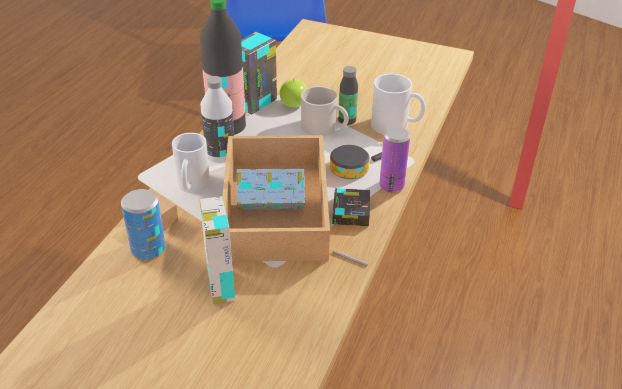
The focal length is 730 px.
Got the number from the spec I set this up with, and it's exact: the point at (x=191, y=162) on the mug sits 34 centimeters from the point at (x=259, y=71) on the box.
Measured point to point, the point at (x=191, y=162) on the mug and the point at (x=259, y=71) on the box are 34 centimeters apart.
